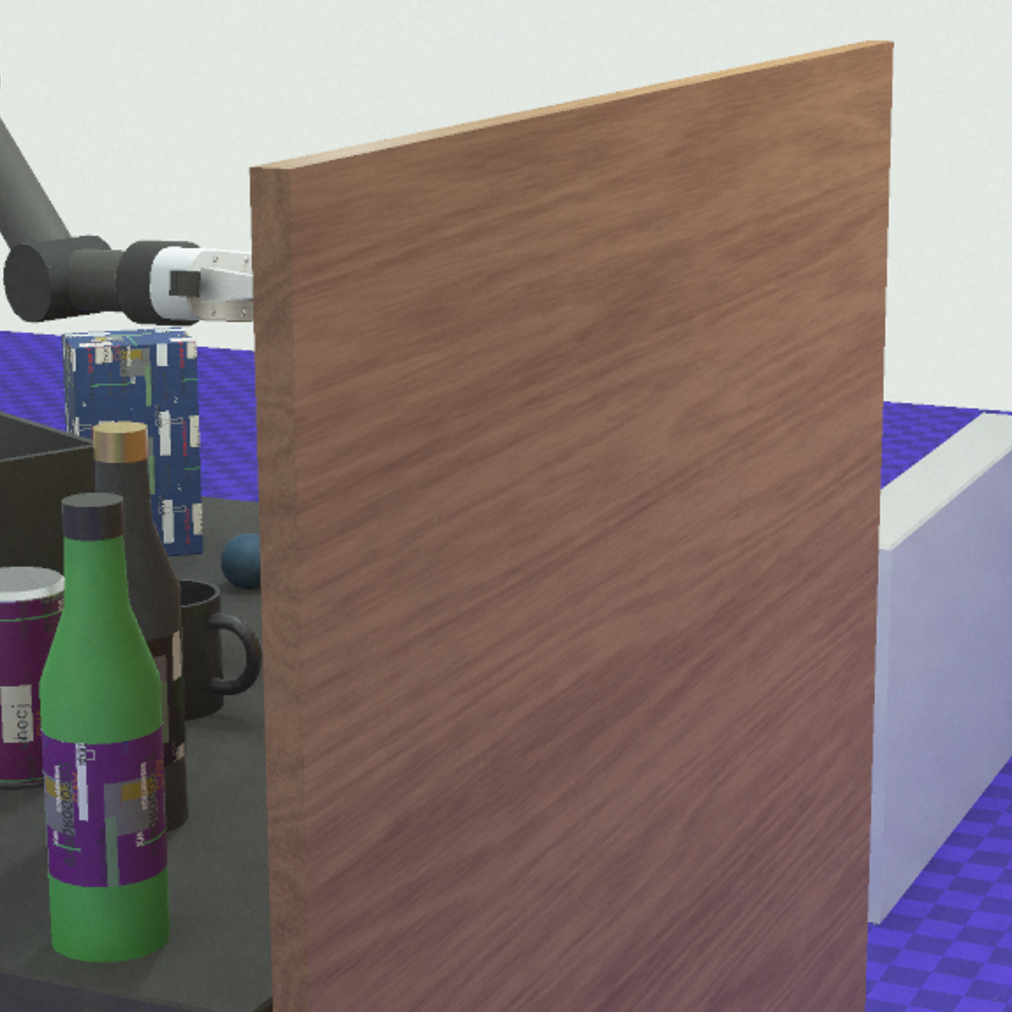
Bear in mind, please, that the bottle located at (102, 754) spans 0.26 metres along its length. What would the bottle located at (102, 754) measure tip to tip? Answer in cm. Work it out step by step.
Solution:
True span = 26.0 cm (as stated)
So the length is 26.0 cm.
